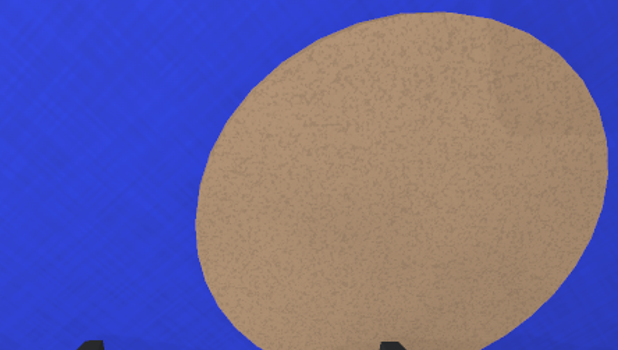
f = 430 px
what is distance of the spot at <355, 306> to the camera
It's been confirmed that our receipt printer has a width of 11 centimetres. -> 12 centimetres
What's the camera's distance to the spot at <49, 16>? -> 8 centimetres
